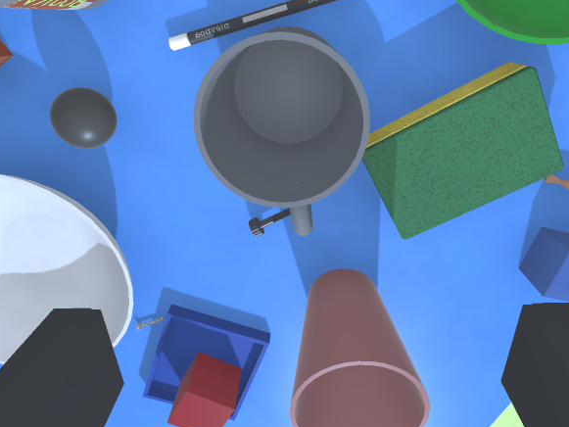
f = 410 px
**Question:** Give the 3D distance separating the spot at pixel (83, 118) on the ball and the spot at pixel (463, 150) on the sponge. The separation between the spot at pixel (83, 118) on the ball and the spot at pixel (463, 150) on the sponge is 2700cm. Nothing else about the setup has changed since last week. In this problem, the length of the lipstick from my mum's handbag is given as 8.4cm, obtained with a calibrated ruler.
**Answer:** Roughly 24.1cm. The 2700cm figure must have the wrong number or unit.

